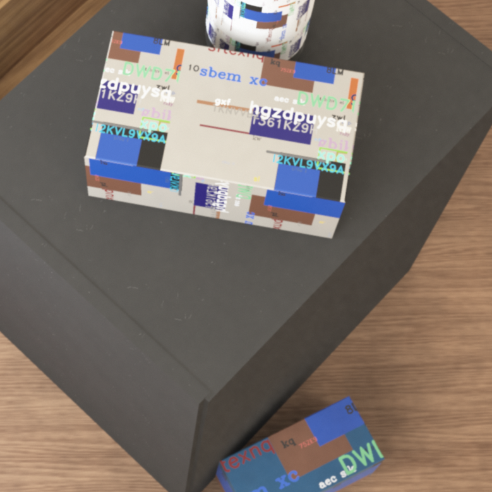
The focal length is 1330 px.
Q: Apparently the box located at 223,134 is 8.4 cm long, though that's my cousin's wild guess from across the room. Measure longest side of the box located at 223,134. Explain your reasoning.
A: Distance: about 82.3 cm
Edge pixels: (94, 113), (352, 156)
Size in the image = sqrt((352 - 94)^2 + (156 - 113)^2) = 262 px
Physical size = distance * size in the image / focal length = 82.3 * 262 / 1330 = 16.2 cm
